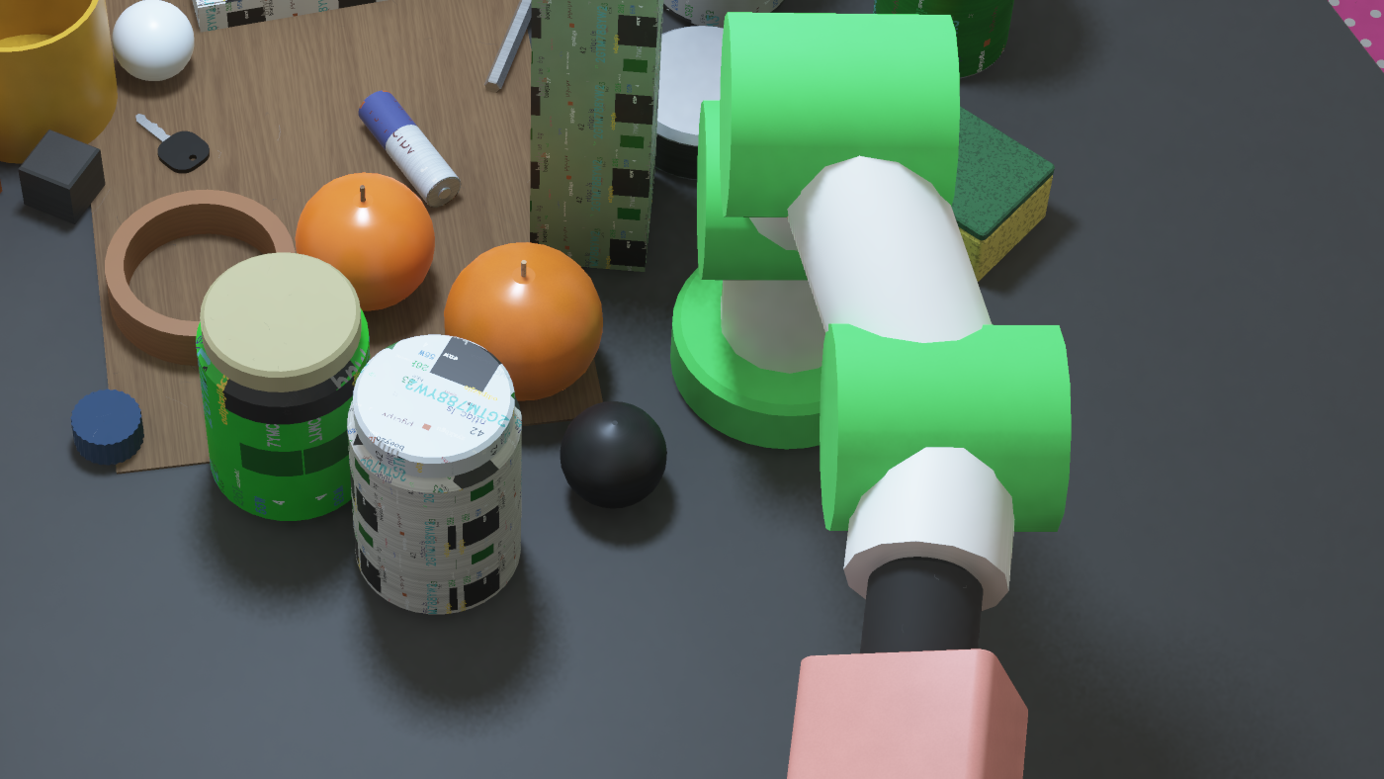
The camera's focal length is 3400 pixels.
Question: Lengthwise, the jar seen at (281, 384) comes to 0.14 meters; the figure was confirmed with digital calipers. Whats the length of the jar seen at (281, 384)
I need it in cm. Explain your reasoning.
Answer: Actual size = 14.0 cm, as given
There's nothing to calculate: the length is 14.0 cm.
